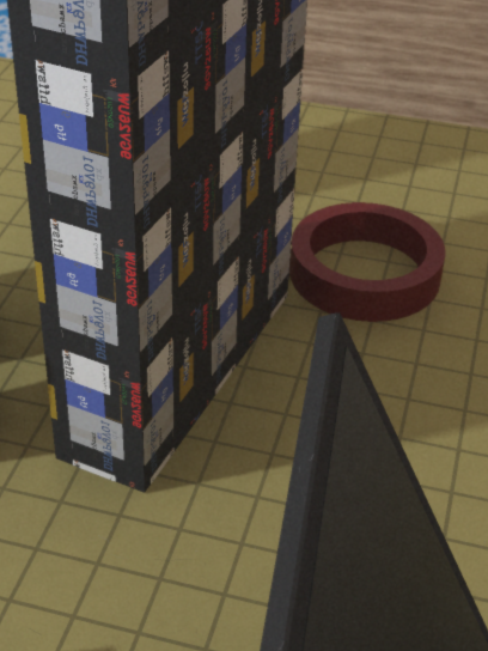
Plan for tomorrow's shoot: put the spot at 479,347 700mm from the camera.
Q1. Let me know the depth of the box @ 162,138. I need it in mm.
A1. 492mm

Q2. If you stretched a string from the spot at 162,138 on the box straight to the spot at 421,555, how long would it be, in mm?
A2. 206mm

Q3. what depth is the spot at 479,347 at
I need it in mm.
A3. 702mm

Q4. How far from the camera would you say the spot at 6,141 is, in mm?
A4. 876mm

